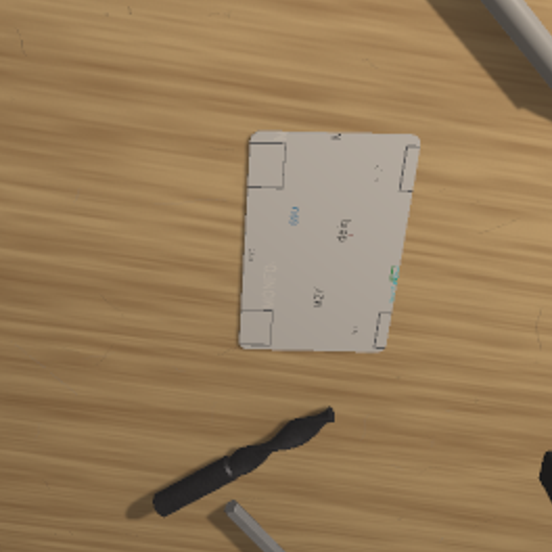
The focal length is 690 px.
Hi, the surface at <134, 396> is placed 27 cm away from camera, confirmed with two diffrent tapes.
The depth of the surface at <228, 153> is 21.8 cm.
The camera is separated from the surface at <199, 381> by 26.8 cm.
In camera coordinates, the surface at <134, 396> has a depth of 27 cm.
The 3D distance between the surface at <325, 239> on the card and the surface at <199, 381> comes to 7.6 cm.
